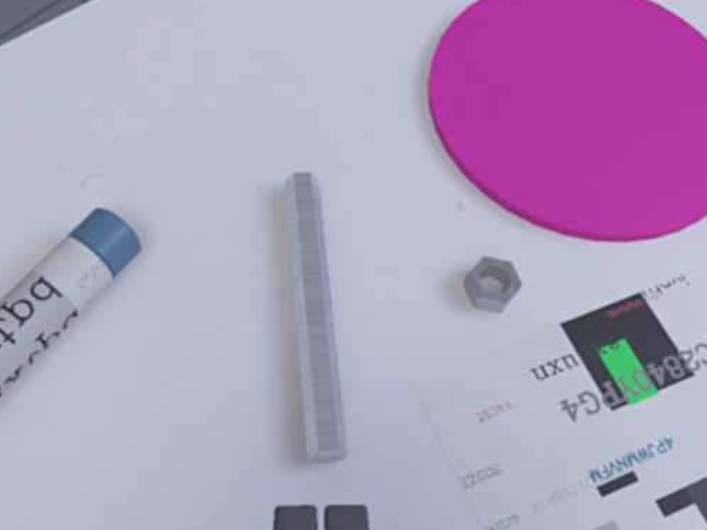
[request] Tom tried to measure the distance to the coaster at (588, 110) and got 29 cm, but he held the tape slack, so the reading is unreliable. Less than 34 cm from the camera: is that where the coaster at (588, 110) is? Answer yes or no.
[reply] Yes.
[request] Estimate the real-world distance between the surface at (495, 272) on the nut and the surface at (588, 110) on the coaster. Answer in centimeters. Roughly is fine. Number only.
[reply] 7
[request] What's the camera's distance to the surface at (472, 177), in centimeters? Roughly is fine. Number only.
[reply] 24
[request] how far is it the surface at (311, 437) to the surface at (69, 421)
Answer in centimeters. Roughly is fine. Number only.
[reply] 6
